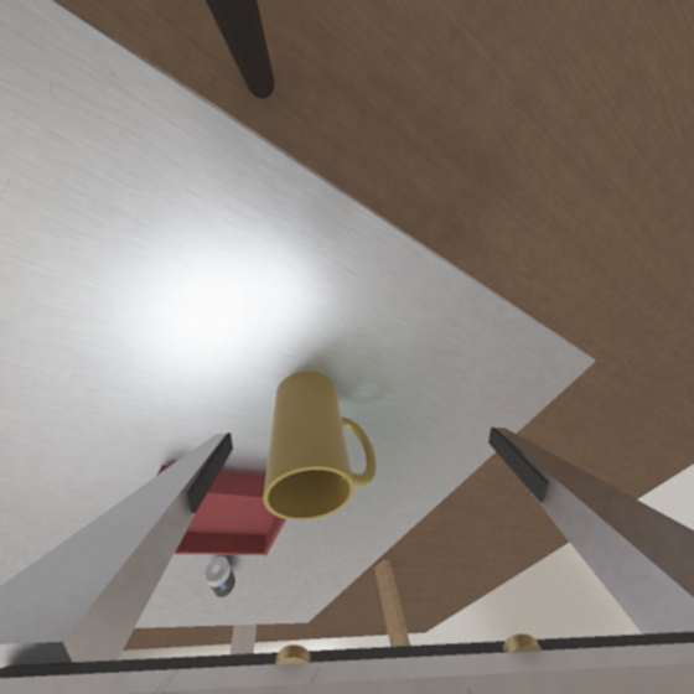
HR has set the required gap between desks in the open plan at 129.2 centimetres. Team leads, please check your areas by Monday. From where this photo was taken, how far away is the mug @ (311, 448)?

Roughly 18.5 centimetres.

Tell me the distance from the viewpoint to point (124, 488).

Depth: 31 centimetres.

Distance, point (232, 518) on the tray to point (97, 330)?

Around 30.2 centimetres.

